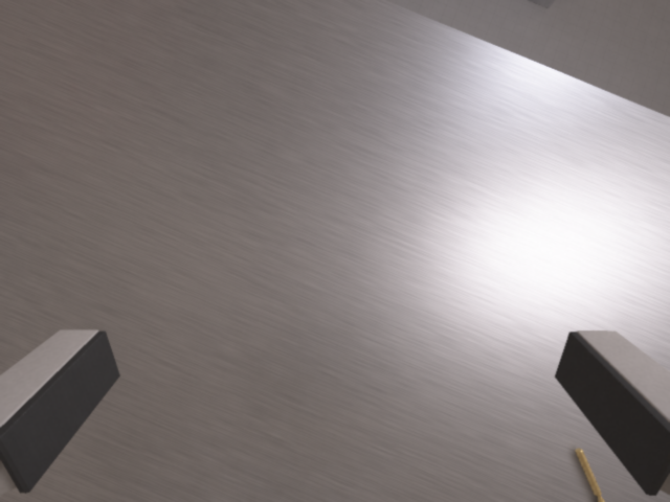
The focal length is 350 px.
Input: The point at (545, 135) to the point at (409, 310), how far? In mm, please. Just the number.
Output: 146
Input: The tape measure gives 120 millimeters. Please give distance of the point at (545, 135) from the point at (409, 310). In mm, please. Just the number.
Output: 120
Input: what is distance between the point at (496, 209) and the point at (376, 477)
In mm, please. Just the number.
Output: 141
